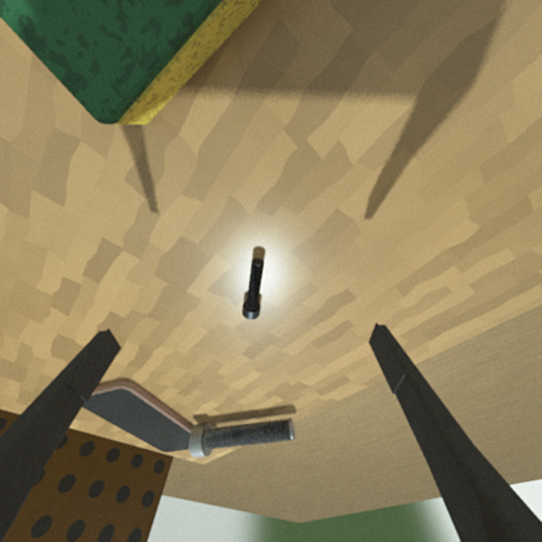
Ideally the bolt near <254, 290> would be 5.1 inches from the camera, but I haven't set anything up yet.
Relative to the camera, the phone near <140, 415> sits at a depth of 9.3 inches.
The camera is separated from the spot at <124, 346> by 7.2 inches.
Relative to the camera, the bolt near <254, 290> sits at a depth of 5.3 inches.
